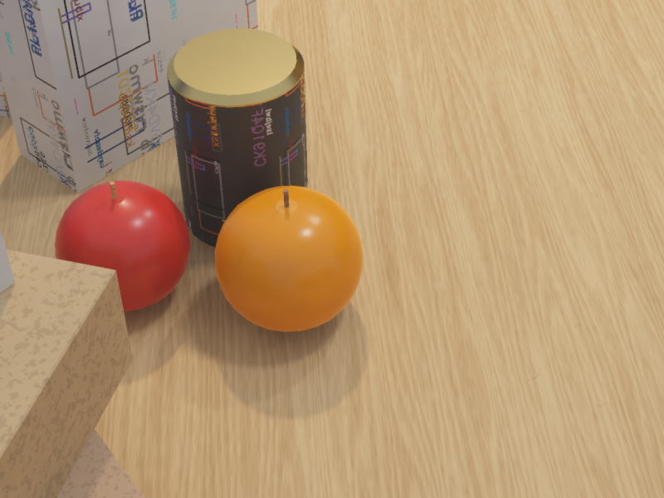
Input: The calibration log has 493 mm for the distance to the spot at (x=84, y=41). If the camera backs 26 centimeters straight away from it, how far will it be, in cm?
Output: 75.3 centimeters
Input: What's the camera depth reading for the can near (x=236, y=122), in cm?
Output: roughly 44.9 centimeters
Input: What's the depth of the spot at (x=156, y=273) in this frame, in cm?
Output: roughly 44.8 centimeters
